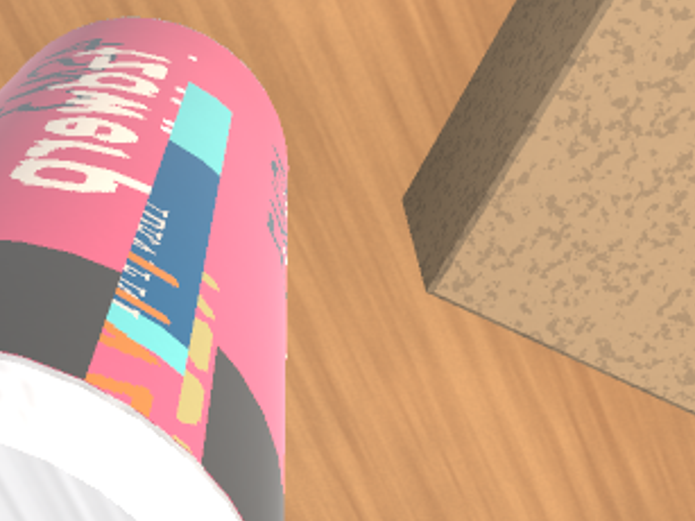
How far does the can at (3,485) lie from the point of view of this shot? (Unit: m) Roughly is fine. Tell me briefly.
Roughly 0.08 meters from the viewpoint.
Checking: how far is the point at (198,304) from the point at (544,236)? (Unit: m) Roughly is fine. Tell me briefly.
The distance is about 0.08 meters.
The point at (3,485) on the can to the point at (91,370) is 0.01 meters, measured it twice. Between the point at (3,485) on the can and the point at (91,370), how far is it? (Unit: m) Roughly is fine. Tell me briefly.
It comes to 0.01 meters.
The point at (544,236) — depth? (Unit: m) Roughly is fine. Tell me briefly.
It's 0.16 meters away.
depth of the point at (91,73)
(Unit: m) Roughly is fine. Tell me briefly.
That's 0.15 meters.
